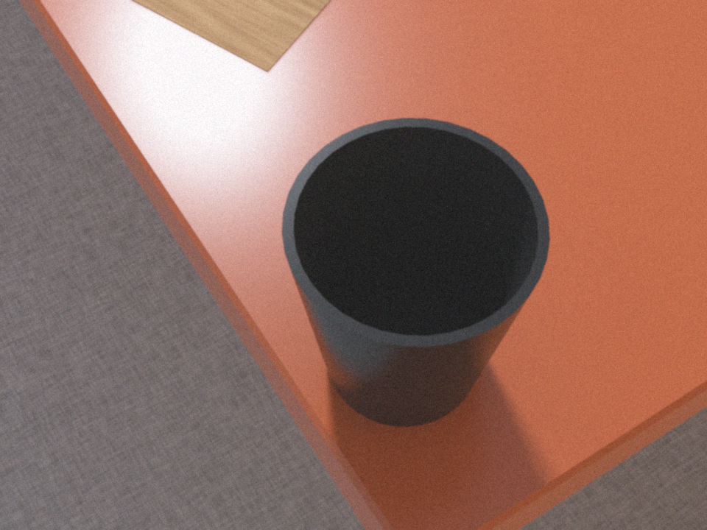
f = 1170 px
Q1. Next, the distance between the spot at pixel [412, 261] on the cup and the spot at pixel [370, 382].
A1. 0.056 m

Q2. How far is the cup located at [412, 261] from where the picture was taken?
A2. 0.363 m

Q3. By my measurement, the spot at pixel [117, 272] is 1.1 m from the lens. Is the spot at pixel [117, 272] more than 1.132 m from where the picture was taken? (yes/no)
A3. no

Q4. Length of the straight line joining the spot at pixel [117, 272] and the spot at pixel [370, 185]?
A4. 0.815 m

